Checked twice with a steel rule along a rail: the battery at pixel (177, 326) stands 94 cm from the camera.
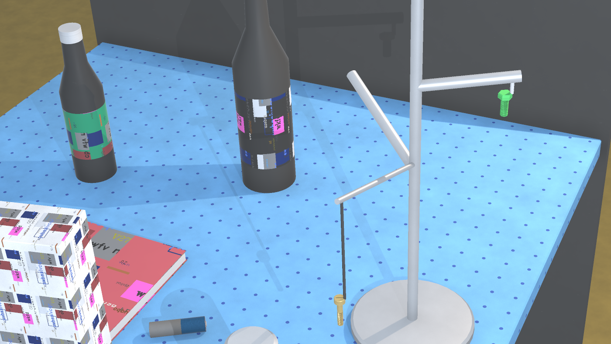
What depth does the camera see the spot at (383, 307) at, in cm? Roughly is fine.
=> about 95 cm
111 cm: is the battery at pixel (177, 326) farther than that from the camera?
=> no
